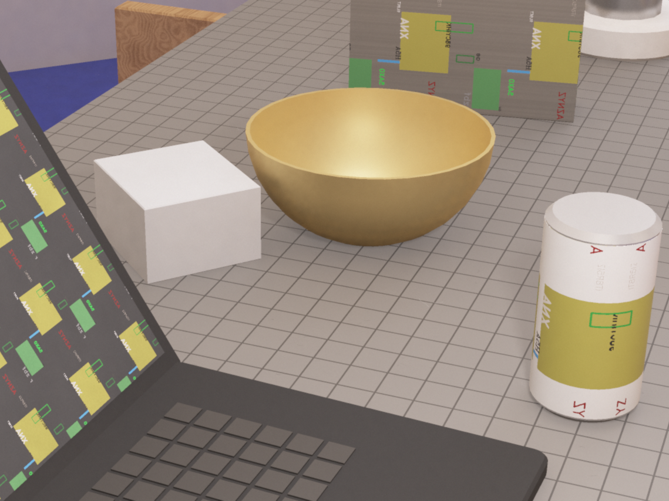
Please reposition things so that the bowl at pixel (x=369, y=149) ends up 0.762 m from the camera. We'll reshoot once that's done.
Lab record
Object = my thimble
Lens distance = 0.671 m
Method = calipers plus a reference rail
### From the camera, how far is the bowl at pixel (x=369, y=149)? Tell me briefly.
Approximately 1.128 m.

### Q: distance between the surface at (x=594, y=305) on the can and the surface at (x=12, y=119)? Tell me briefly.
~0.347 m

